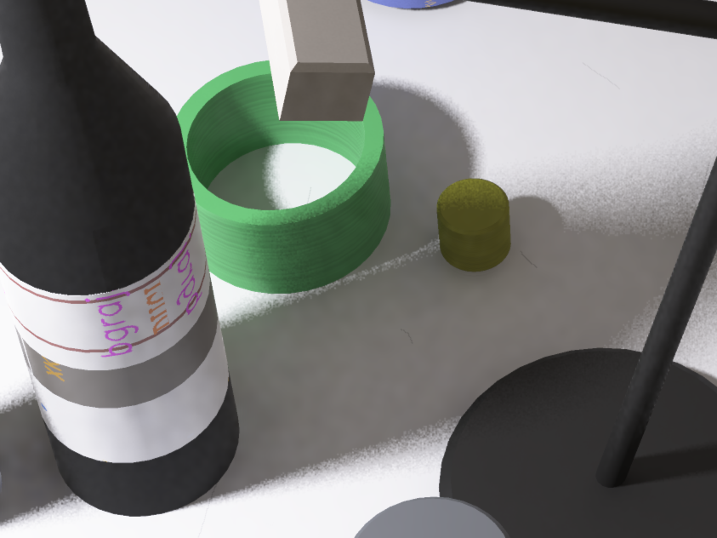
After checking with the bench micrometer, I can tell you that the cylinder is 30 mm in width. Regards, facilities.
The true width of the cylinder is 30 mm.
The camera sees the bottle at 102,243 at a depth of 897 mm.
